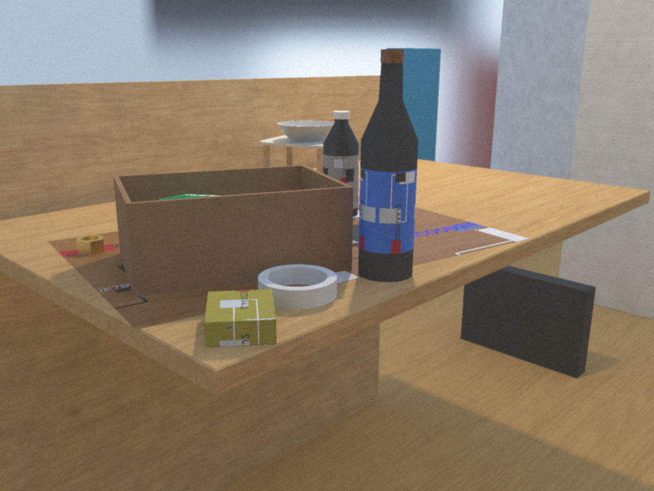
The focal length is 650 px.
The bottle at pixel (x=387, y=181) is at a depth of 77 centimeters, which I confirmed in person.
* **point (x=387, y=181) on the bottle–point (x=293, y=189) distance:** 24.4 centimeters
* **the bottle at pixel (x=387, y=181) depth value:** 77 centimeters
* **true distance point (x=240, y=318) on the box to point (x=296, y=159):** 101.9 centimeters
